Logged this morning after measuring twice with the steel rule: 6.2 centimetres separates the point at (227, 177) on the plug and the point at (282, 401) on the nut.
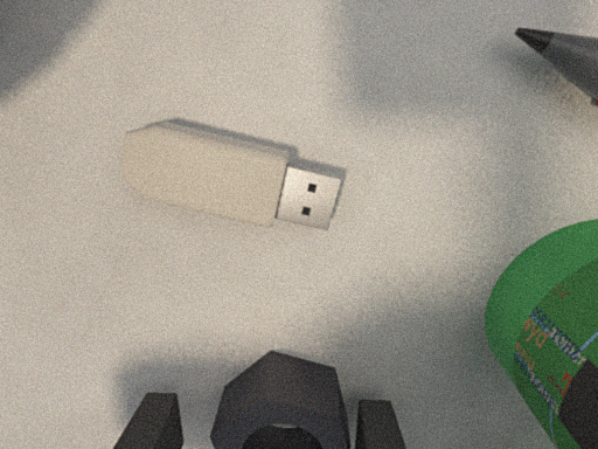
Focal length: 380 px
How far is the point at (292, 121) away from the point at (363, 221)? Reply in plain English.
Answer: Measured in 3D, the distance from the point at (292, 121) to the point at (363, 221) is 3.3 centimetres.
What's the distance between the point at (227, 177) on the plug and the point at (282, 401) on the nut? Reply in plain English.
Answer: A string stretched from the point at (227, 177) on the plug to the point at (282, 401) on the nut would measure 6.2 centimetres.
